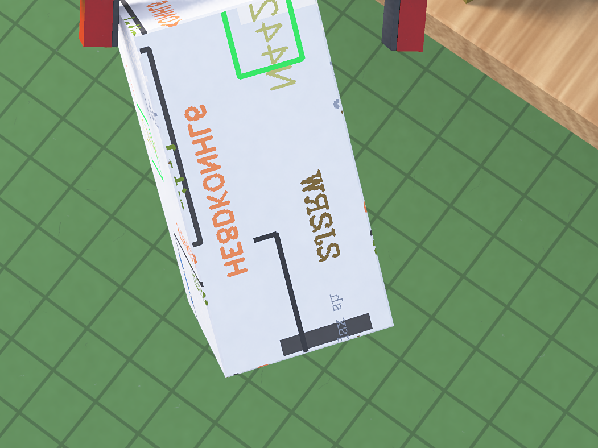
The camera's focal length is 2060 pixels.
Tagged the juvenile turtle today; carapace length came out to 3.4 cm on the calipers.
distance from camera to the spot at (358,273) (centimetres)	71.3
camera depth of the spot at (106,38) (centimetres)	70.2
